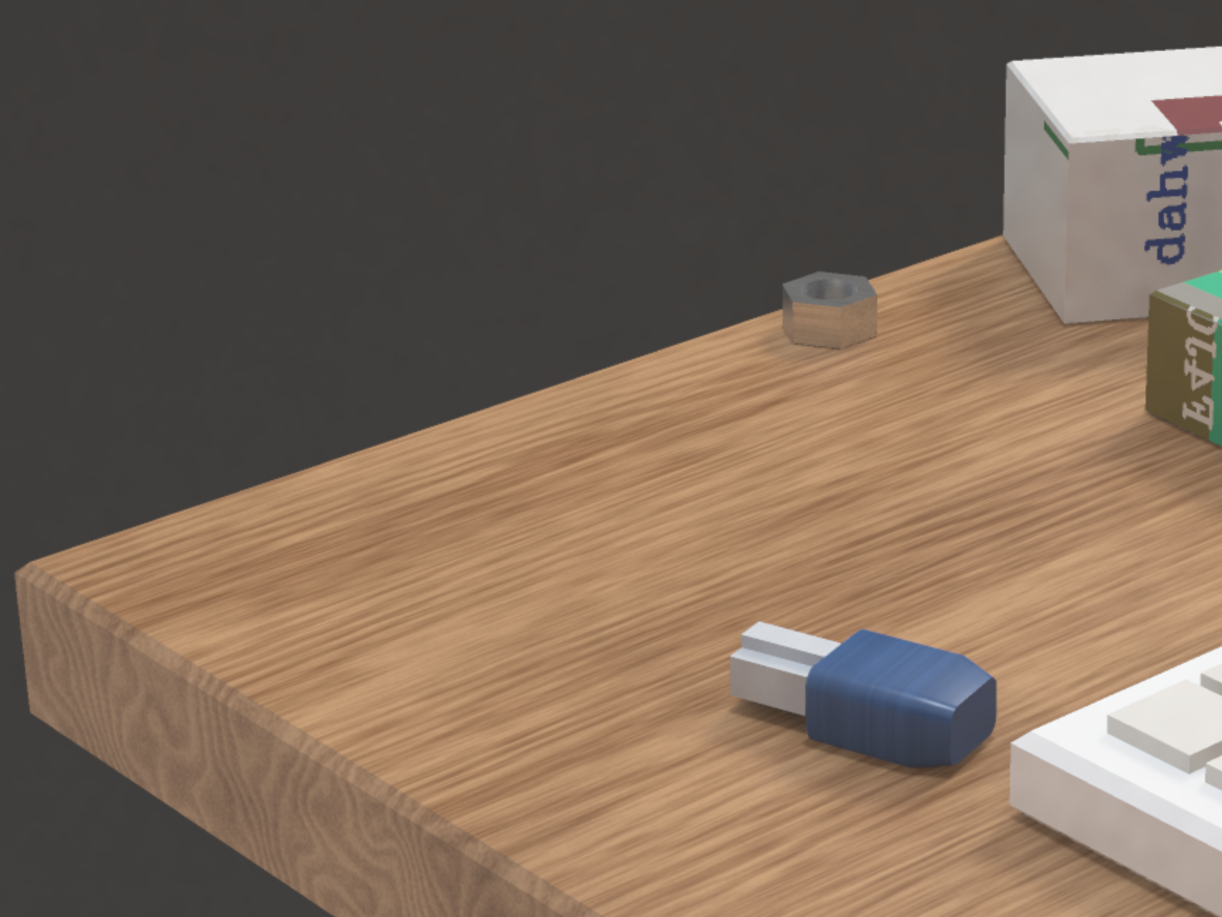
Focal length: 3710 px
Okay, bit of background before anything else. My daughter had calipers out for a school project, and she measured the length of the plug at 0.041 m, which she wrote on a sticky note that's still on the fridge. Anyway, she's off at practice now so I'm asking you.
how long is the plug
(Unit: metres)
0.041 m
